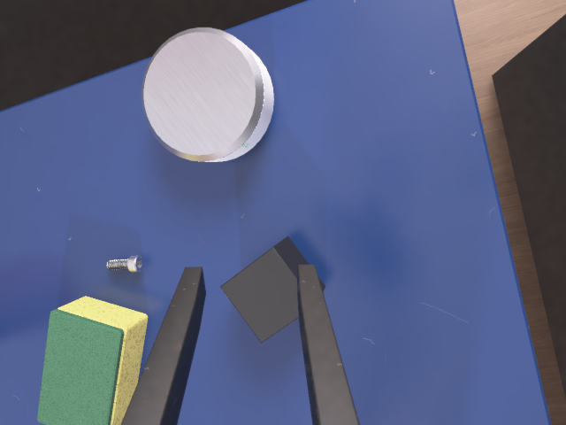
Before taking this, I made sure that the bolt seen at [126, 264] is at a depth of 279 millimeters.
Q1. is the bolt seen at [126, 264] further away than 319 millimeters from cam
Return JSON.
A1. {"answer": false}

